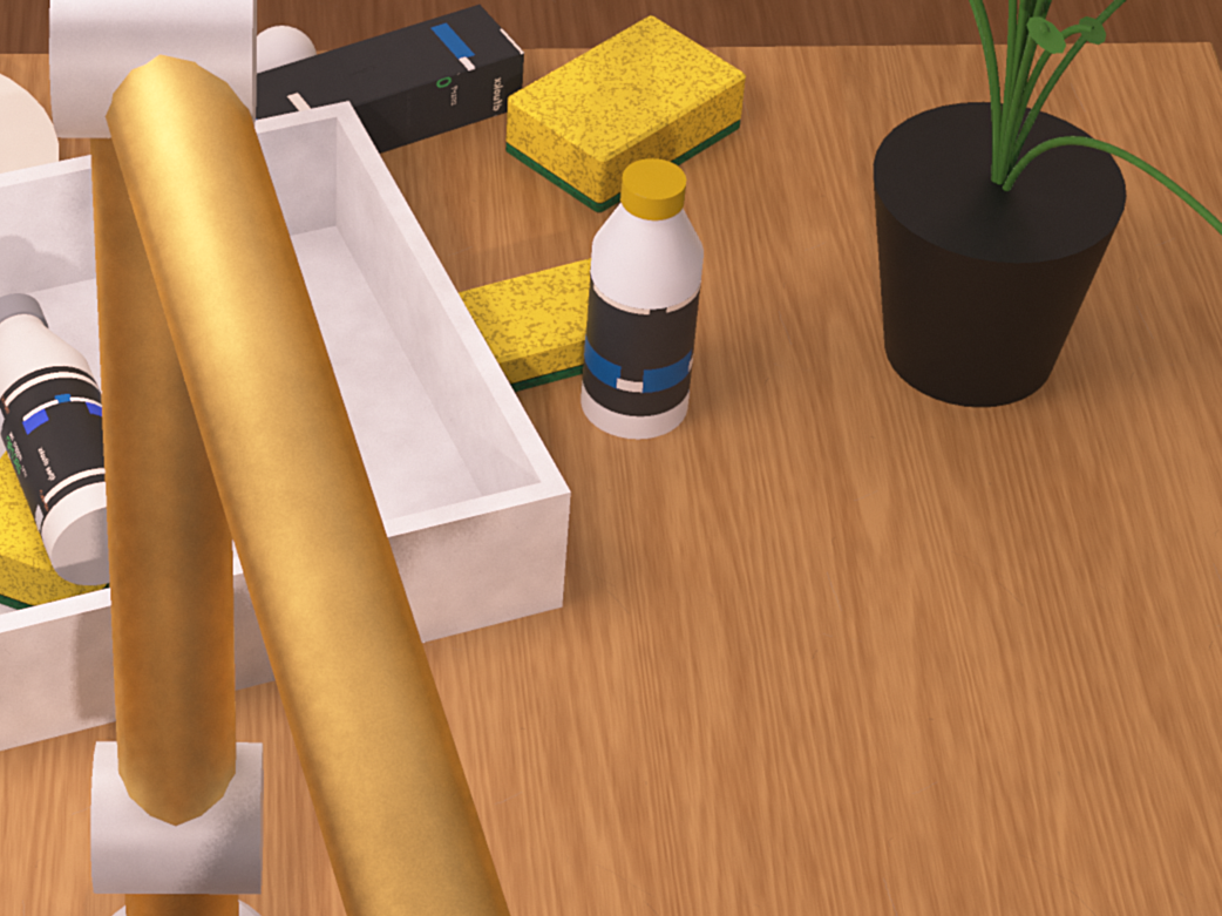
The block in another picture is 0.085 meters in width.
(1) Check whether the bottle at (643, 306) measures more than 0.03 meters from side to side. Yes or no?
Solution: yes
